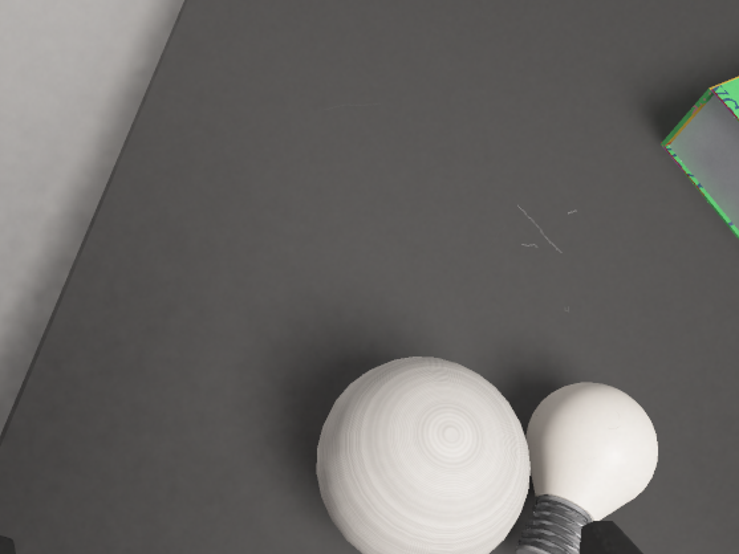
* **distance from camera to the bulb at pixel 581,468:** 19.7 cm.
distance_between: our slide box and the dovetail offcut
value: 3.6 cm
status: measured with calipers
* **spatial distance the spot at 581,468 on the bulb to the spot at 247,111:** 17.3 cm.
